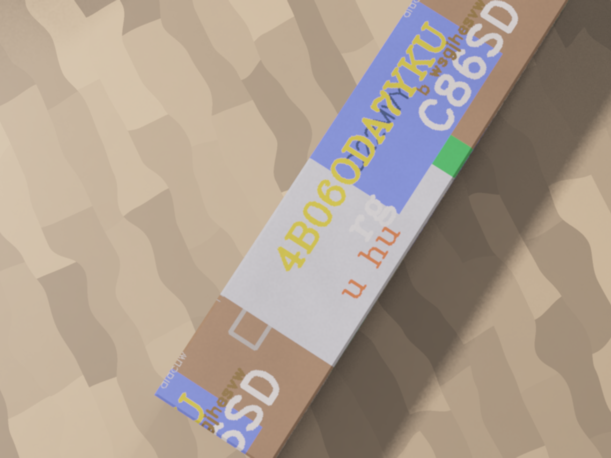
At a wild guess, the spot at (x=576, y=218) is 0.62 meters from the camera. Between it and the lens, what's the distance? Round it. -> 0.51 meters.
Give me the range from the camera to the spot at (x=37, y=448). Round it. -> 0.5 meters.
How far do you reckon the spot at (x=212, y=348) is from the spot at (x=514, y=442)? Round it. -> 0.11 meters.
